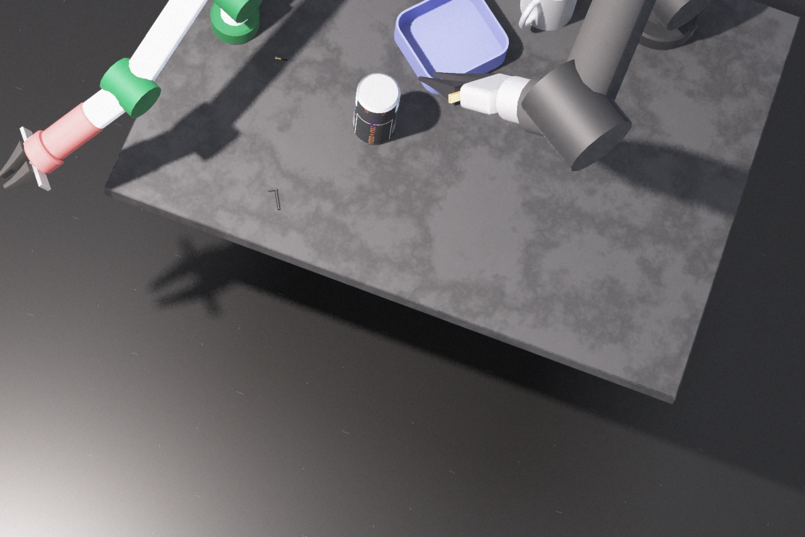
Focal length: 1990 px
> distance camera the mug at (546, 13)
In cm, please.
311 cm
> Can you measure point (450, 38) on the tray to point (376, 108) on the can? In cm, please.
25 cm
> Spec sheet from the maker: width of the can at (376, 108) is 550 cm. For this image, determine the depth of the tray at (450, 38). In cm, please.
314 cm
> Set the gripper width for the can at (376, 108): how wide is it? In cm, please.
About 6 cm, going by the photo. Is 550 cm a typo?
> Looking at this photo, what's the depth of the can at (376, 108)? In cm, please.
296 cm
